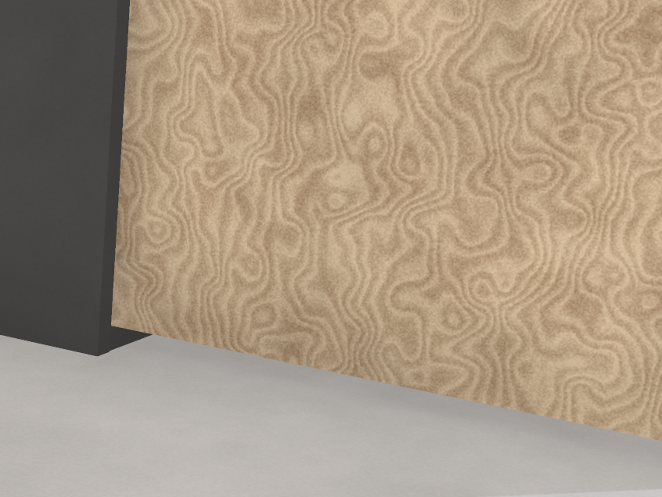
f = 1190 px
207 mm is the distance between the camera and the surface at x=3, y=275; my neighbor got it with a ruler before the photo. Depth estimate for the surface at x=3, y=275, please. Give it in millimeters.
207 mm
